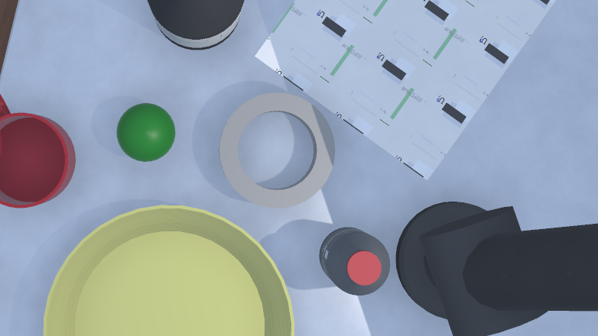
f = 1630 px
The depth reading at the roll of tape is 1.56 metres.
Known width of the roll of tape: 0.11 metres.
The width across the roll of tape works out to 0.11 metres.
